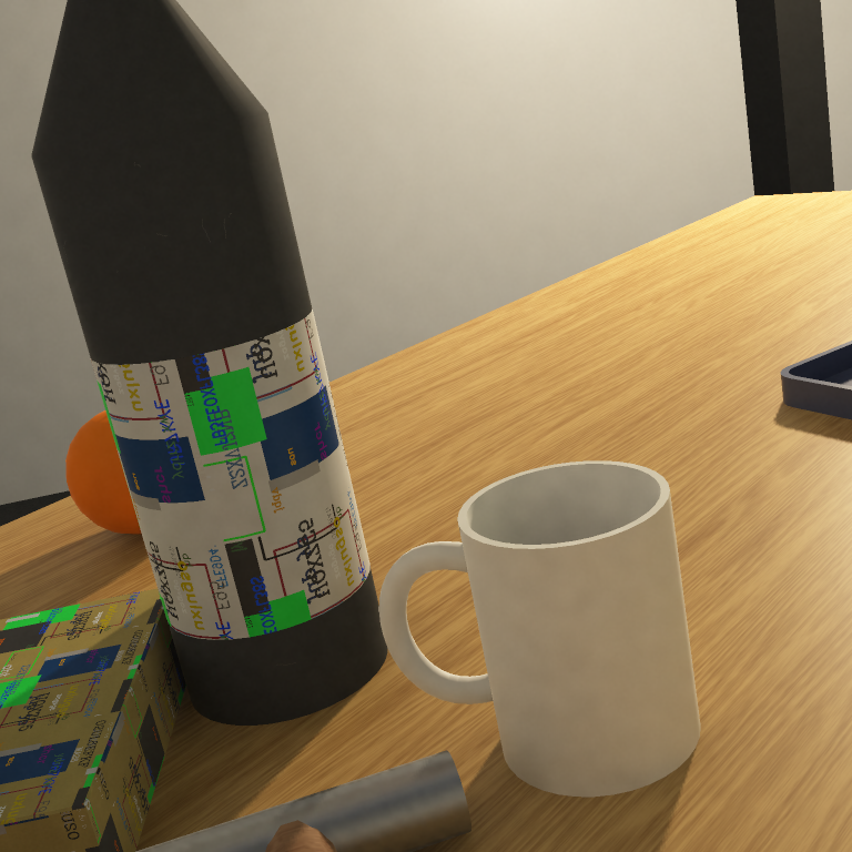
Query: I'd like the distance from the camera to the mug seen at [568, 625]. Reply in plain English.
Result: I'd estimate 361 mm.
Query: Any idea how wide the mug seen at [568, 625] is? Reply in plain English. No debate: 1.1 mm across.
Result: That 1.1 mm doesn't fit this picture. I'd estimate 107 mm.
